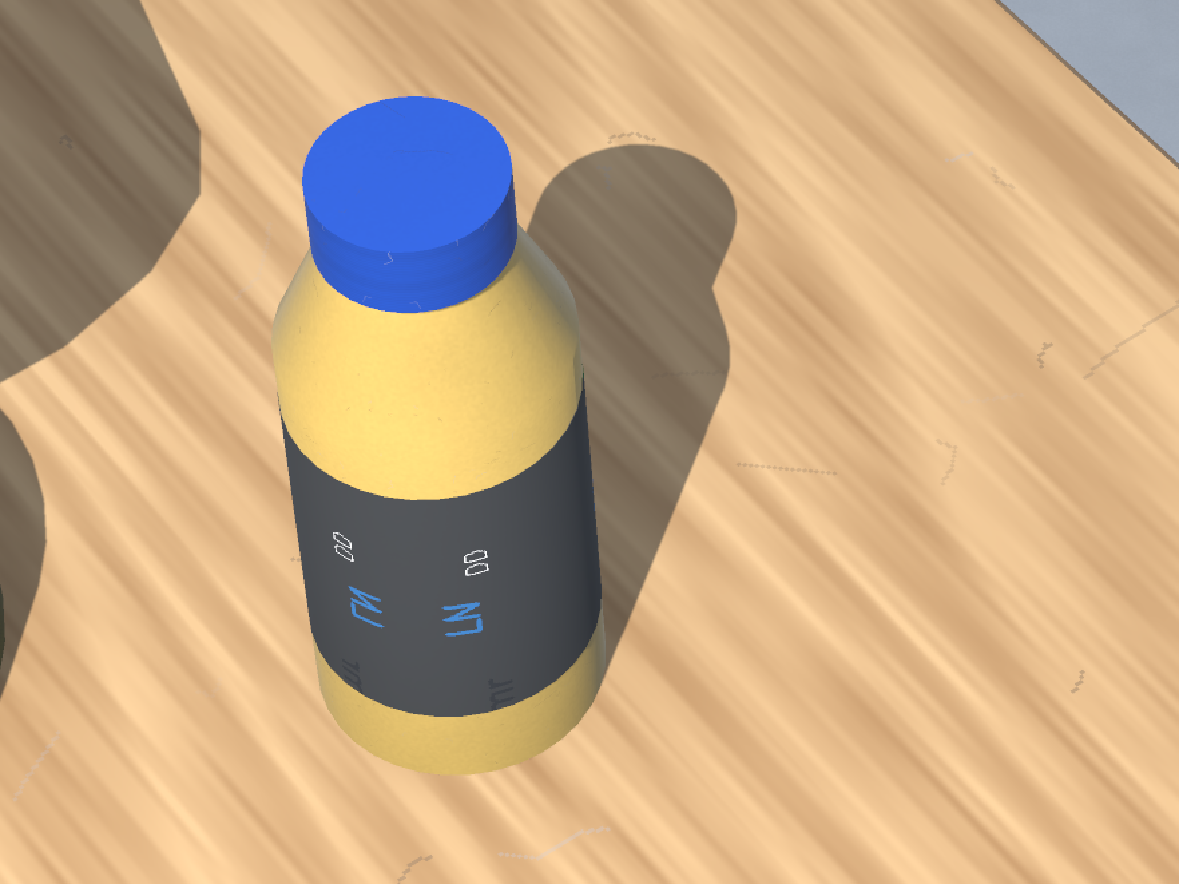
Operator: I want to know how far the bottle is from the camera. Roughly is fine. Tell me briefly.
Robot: Its depth is about 88 cm.
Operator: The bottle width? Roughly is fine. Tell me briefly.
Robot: Close to 4 cm.
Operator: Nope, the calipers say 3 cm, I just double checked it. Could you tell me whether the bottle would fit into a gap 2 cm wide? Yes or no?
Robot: no
